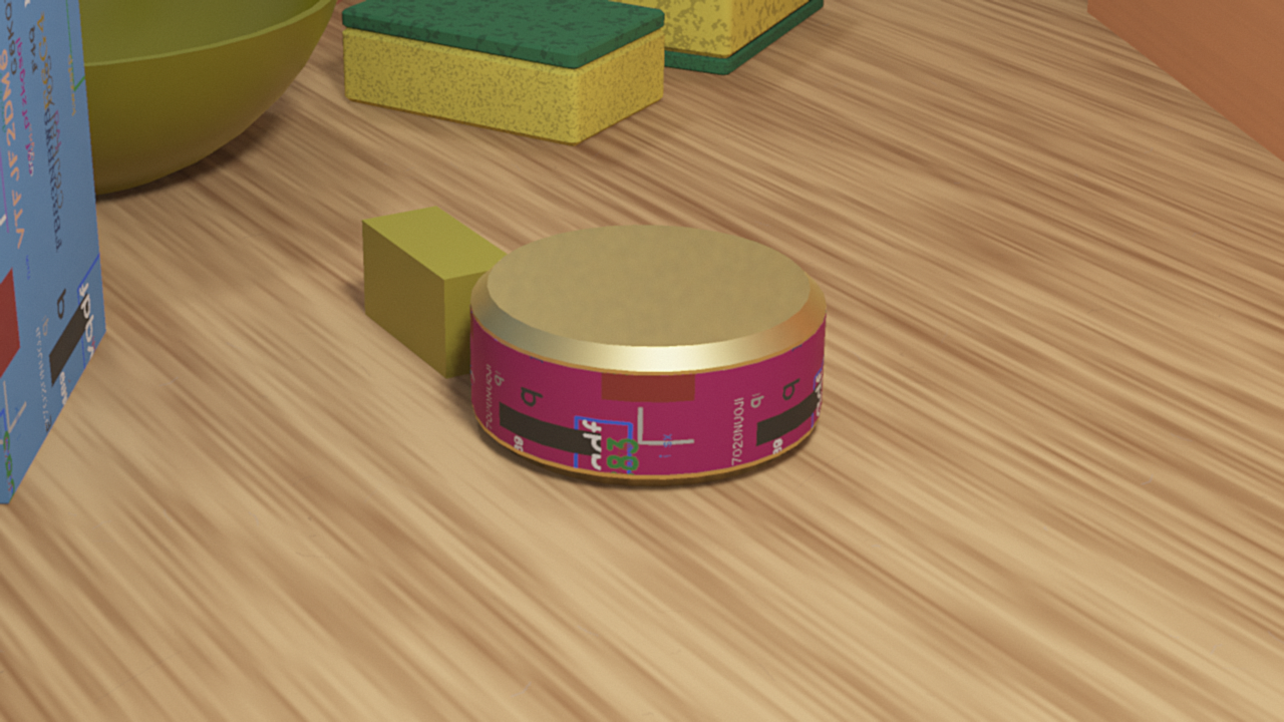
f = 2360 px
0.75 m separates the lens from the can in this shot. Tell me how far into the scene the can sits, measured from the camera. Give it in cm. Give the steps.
Depth = 75.0 cm (your figure)
Answer: 75.0 cm
